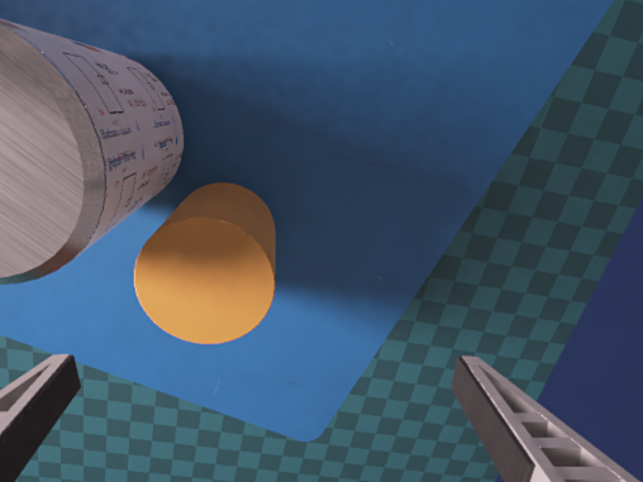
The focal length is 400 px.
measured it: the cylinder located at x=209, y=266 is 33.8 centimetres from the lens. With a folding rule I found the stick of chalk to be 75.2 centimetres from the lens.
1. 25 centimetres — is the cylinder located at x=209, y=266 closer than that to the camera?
no
